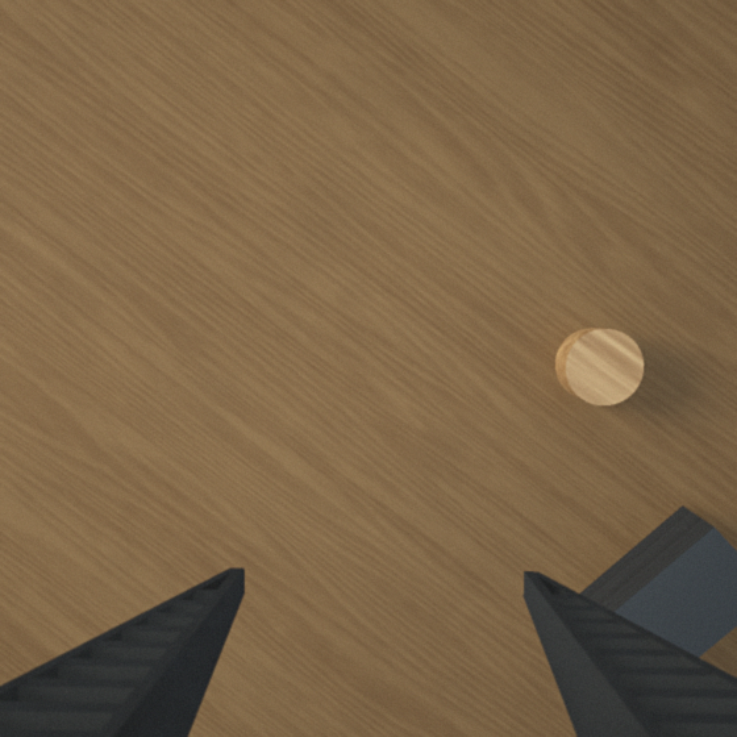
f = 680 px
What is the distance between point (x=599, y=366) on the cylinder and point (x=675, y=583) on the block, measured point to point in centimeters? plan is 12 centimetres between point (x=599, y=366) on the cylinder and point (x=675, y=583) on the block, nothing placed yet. Around 10 centimetres.
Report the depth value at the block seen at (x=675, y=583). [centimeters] Around 30 centimetres.
